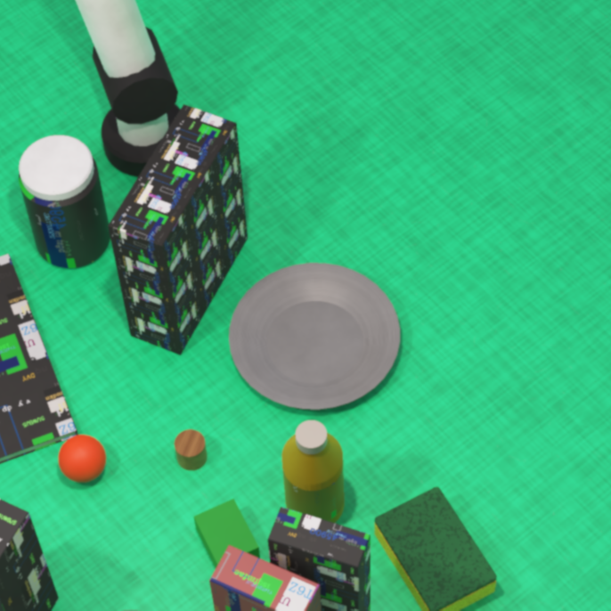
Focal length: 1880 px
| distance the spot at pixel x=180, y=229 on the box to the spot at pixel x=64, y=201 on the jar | 0.17 metres |
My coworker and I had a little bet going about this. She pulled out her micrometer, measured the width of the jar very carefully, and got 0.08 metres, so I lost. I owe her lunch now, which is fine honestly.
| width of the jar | 0.08 metres |
